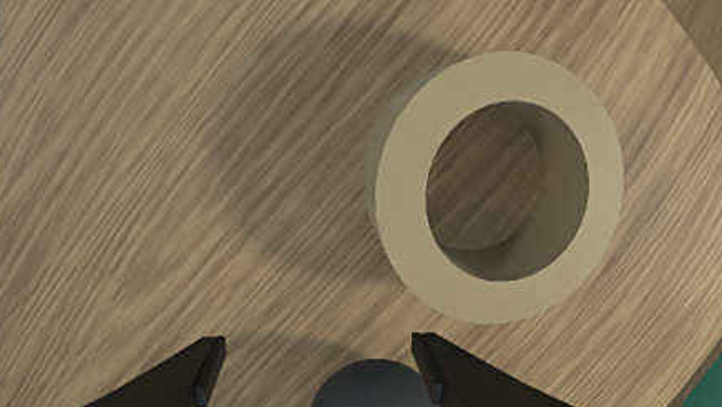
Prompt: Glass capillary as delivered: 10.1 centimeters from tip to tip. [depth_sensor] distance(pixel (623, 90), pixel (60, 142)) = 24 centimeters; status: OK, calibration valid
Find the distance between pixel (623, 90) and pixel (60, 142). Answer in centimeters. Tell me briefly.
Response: Straight line: 24 centimeters.

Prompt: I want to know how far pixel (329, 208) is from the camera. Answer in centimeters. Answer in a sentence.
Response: That's 17.6 centimeters.

